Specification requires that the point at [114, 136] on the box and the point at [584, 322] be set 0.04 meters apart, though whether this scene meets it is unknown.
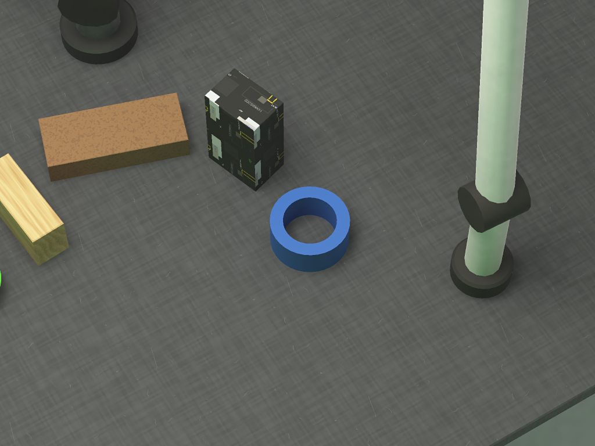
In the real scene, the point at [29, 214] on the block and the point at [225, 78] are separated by 0.33 meters, point to point.
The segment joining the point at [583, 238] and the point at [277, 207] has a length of 0.44 meters.
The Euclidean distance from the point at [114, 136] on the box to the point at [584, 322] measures 0.72 meters.
